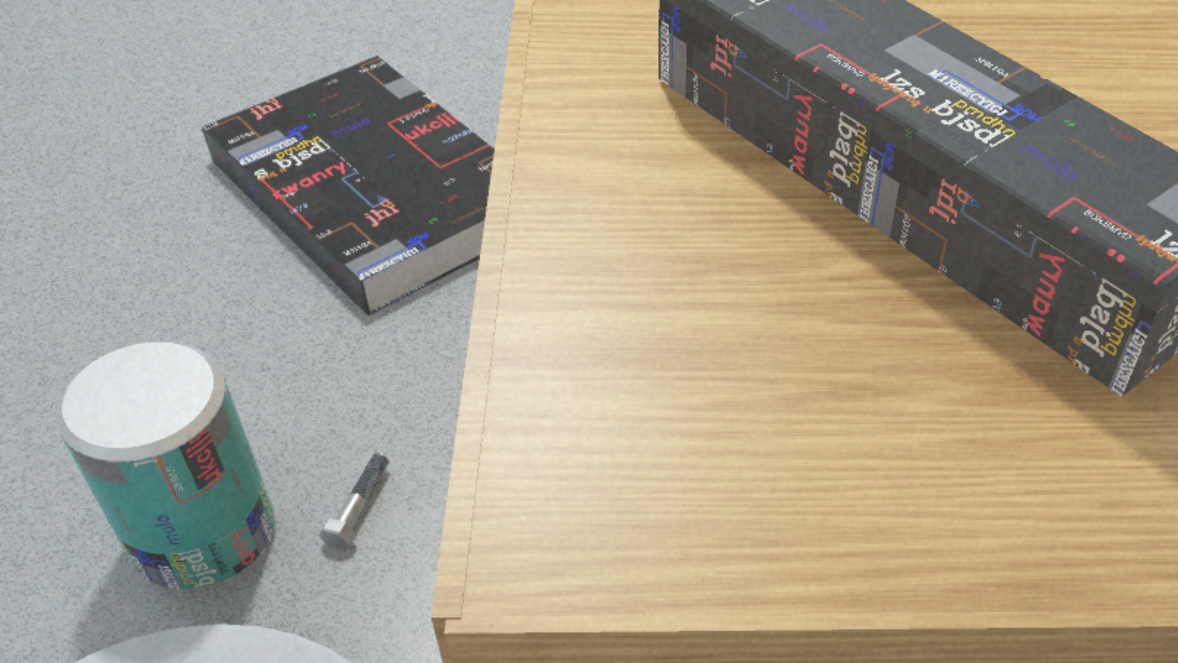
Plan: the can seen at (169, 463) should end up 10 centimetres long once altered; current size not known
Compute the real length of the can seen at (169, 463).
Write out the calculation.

Depth ~ 60.3 cm
Opposite edges: (115, 351), (228, 578)
Size in pixels = sqrt((228 - 115)**2 + (578 - 351)**2) = 254 px
Focal length ~ 1240 px
True size = depth * size in pixels / focal length = 60.3 * 254 / 1240 = 12.4 cm
